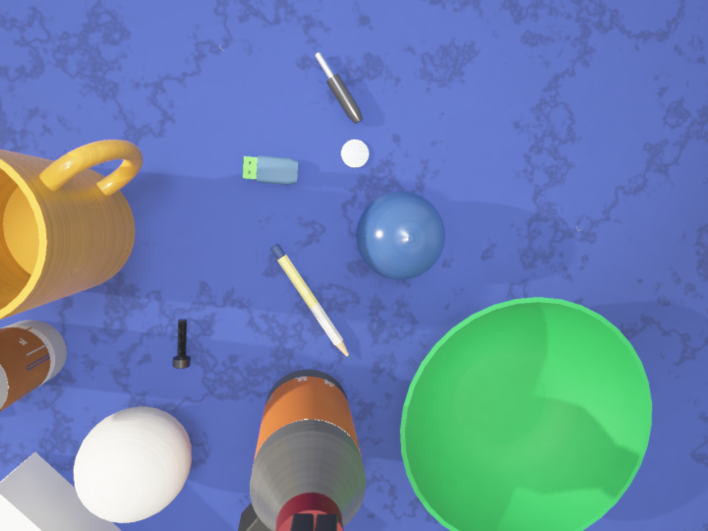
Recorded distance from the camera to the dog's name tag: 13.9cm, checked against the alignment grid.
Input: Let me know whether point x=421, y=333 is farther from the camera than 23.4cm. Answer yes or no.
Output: yes
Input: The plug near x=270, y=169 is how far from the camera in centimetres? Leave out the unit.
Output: 31
